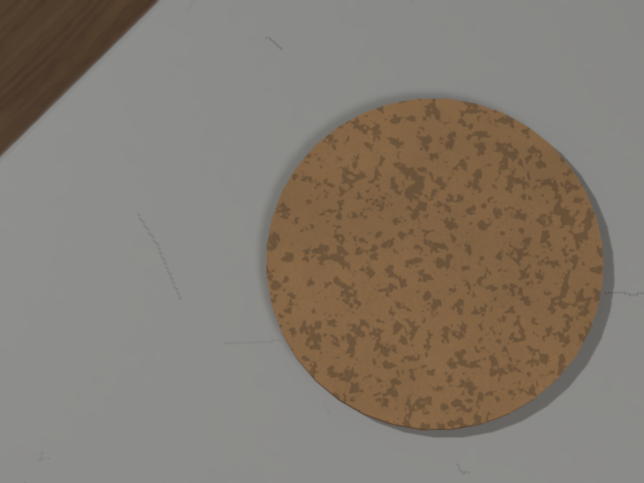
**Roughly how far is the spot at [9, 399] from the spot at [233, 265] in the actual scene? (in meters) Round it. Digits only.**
0.07

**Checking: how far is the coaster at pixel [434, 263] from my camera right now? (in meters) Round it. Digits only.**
0.46

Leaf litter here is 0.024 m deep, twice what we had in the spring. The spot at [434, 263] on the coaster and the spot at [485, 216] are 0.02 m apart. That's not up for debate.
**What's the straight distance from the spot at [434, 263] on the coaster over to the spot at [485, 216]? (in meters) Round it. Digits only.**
0.02

